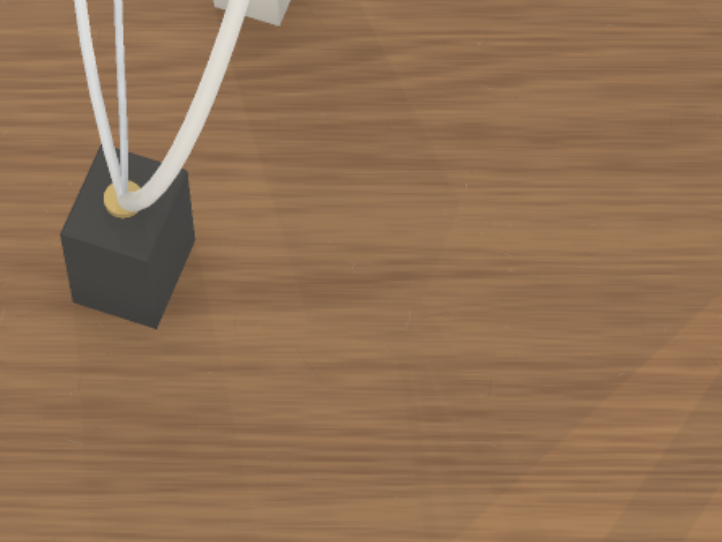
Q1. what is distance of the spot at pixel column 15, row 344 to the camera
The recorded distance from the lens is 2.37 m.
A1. 2.37 m

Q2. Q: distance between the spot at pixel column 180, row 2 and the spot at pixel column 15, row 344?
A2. 0.31 m

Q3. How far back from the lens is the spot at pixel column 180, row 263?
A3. 2.38 m

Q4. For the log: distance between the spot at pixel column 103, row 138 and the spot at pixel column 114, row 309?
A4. 0.16 m

